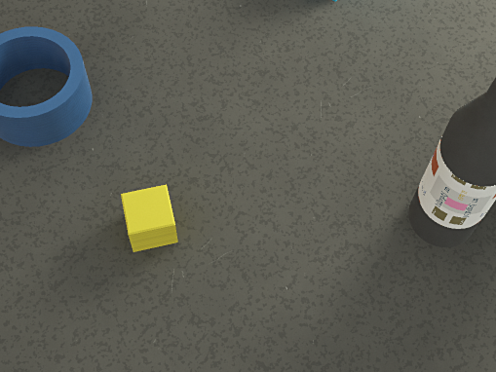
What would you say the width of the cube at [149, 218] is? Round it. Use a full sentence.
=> The cube at [149, 218] has a width of 0.04 m.
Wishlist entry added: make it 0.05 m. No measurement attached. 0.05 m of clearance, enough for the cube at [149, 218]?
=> yes
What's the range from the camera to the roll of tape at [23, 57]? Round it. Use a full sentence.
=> The camera is separated from the roll of tape at [23, 57] by 0.69 m.
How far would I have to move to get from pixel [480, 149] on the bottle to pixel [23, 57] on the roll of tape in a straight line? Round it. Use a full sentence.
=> A string stretched from pixel [480, 149] on the bottle to pixel [23, 57] on the roll of tape would measure 0.43 m.
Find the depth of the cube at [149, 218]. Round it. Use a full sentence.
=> Seen from the camera, the cube at [149, 218] lies at a depth of 0.6 m.
